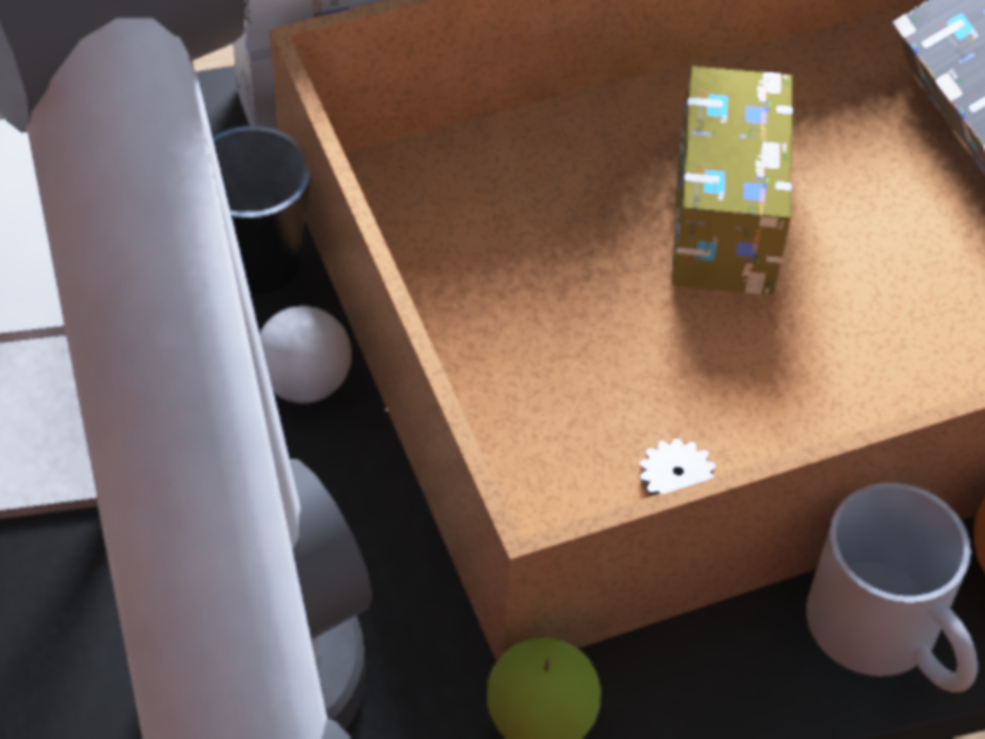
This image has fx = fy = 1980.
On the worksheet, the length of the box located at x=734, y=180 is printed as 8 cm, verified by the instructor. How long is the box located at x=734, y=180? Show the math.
Actual size = 8.0 cm (your figure)
There's nothing to calculate: the length is 8.0 cm.
